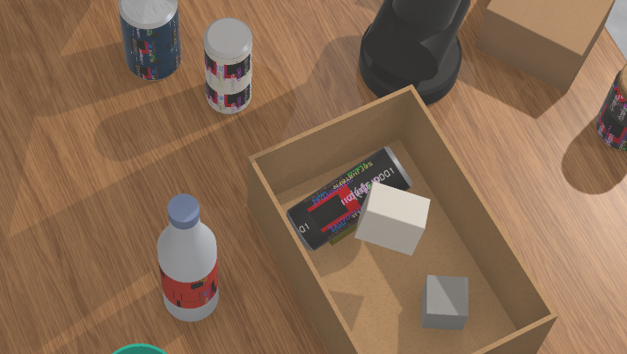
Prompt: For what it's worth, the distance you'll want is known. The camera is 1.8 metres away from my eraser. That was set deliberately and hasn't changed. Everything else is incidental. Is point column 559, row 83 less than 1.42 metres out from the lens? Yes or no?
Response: No.

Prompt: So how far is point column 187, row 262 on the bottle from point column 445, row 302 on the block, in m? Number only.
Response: 0.29

